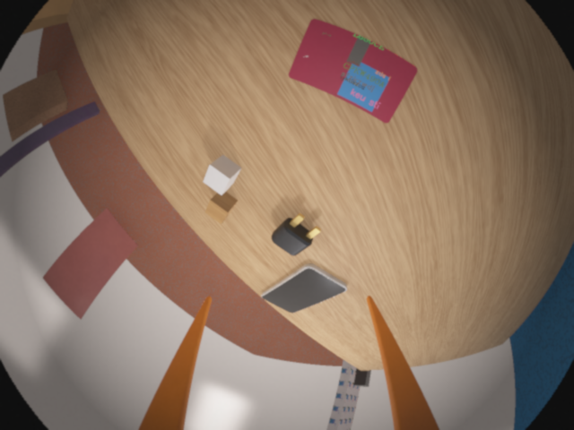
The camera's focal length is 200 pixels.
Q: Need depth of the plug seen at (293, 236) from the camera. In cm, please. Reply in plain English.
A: Its depth is about 20.2cm.
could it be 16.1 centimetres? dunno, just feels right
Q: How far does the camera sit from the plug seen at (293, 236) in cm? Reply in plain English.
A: The plug seen at (293, 236) sits about 20.2cm away.
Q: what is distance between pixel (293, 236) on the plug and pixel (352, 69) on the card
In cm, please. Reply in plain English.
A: Somewhere around 16.1cm.
